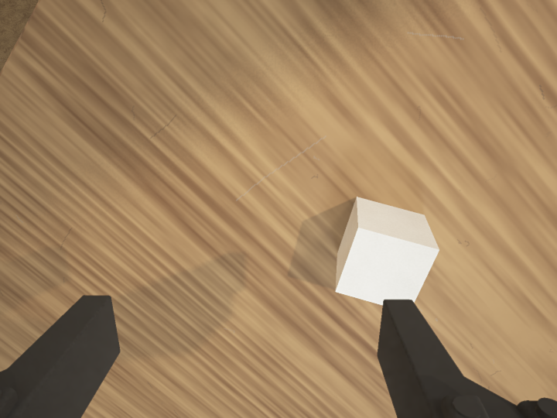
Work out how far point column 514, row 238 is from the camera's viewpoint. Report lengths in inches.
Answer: 7.1
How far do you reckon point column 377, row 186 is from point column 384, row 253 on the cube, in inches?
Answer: 1.5
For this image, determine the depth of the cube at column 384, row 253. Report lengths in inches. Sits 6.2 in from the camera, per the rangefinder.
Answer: 6.2
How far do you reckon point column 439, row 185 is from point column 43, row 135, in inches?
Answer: 8
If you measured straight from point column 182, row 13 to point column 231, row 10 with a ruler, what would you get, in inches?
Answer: 0.9
